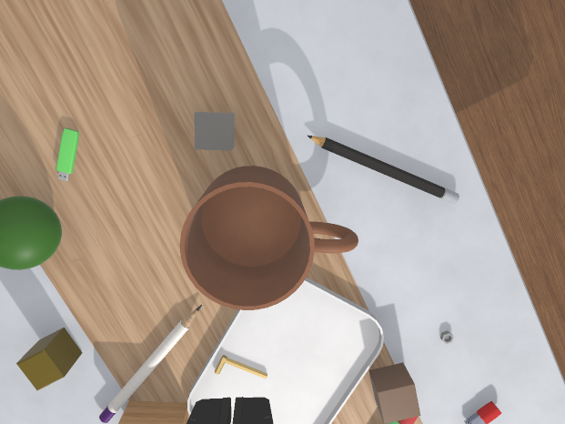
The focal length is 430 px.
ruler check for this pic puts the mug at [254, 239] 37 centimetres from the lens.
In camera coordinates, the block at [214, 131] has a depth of 32 centimetres.
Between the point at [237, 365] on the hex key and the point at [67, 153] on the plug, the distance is 23 centimetres.
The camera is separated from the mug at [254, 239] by 37 centimetres.
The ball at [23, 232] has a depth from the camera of 31 centimetres.
